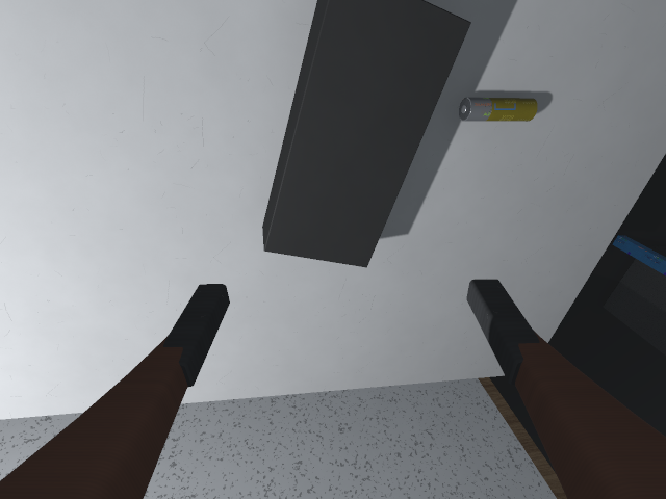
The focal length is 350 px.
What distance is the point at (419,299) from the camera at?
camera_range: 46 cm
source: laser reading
46 cm
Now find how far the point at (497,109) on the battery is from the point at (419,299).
24 cm
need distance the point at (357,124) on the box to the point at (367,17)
7 cm
